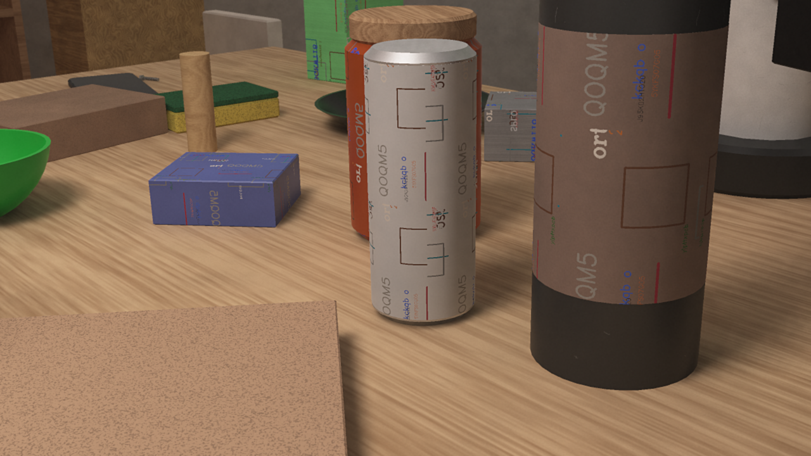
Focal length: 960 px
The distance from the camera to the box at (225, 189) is 0.614 m.
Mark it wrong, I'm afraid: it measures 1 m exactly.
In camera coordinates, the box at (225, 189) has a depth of 1 m.
